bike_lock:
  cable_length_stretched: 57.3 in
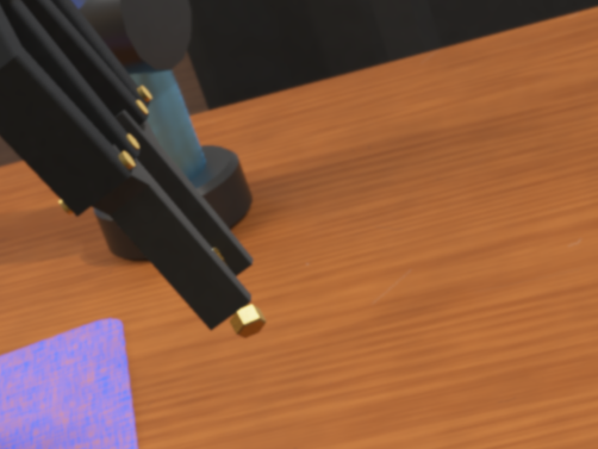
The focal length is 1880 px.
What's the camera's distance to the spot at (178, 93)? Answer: 45.2 in
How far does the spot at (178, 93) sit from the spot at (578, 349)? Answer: 14.4 in
